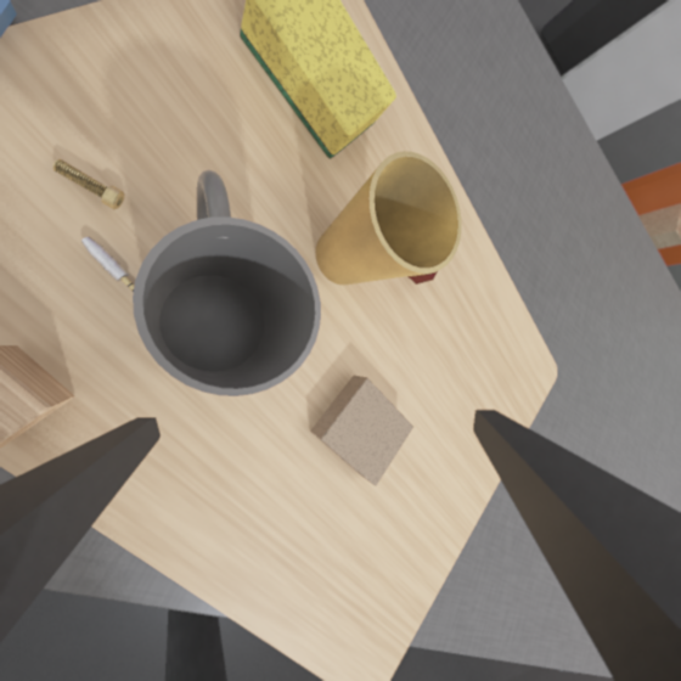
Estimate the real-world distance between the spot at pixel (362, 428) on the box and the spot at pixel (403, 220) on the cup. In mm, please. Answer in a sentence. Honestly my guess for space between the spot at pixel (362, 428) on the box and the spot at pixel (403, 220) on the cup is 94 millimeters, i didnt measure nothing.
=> It's about 162 millimeters.
